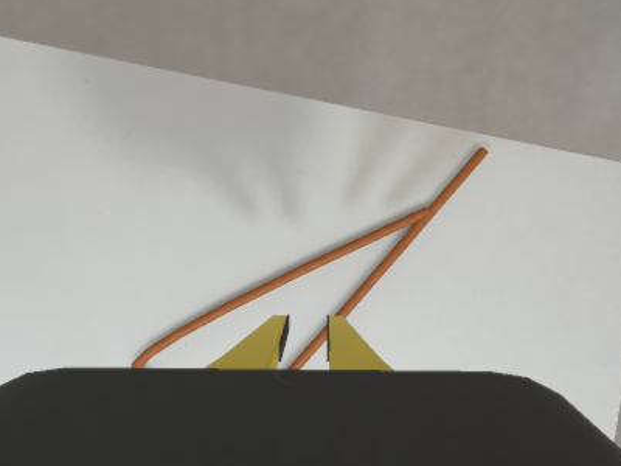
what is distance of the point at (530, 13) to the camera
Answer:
about 104.6cm
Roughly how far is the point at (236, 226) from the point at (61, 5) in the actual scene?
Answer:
about 148cm
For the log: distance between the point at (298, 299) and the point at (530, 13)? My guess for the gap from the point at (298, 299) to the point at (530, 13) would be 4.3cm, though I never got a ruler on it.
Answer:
about 135.3cm
